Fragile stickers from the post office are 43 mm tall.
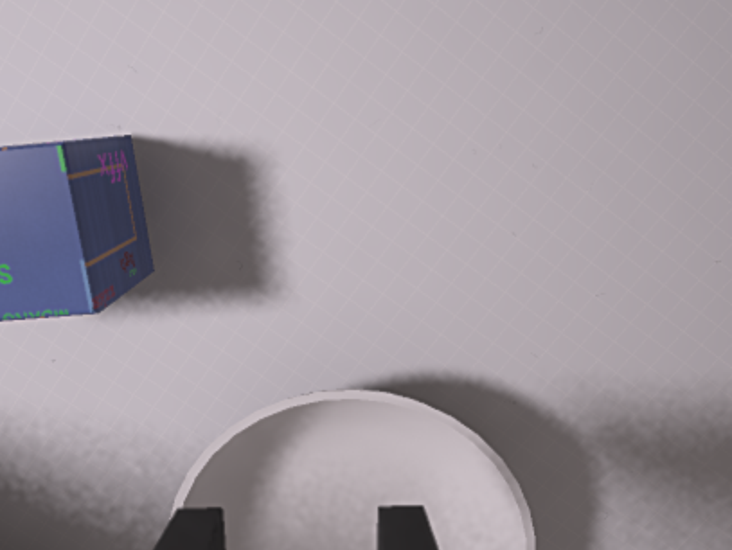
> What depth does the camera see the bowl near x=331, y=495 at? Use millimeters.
238
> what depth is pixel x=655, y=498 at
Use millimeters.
243
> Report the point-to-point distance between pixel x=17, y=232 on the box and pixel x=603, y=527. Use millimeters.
228
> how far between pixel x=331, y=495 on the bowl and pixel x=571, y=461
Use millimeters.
90
